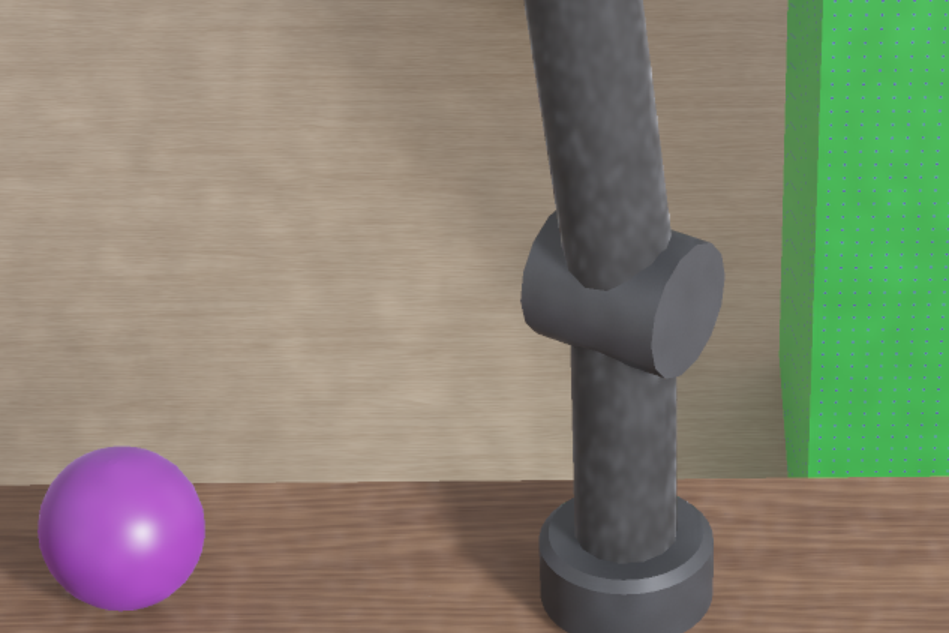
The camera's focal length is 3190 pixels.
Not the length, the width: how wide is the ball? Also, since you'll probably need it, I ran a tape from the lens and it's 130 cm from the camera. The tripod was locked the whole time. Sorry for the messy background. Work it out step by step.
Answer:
Depth = 130.0 cm (from the question)
Opposite edges: (63, 470), (179, 585)
Span in the image = √((179 - 63)² + (585 - 470)²) = 163 px
Actual span = depth × span in the image / focal length = 130.0 × 163 / 3190 = 6.6 cm
